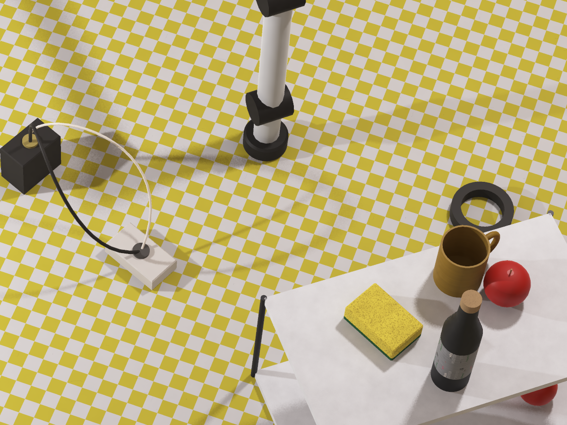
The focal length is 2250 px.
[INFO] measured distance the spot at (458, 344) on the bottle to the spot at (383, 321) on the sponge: 0.18 m
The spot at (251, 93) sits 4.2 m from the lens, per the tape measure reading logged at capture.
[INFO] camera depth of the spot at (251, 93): 4.2 m
